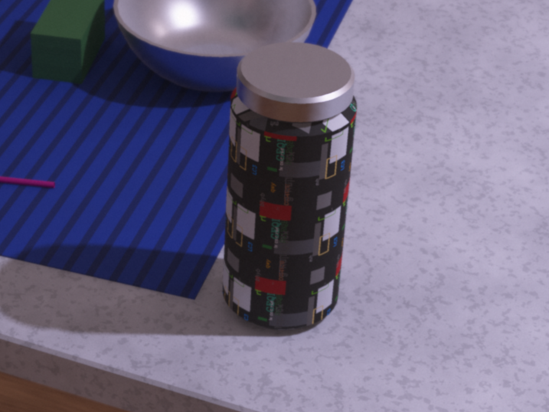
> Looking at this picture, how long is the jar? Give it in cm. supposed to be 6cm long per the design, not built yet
16
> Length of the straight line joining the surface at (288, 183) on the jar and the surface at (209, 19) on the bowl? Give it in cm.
35.2
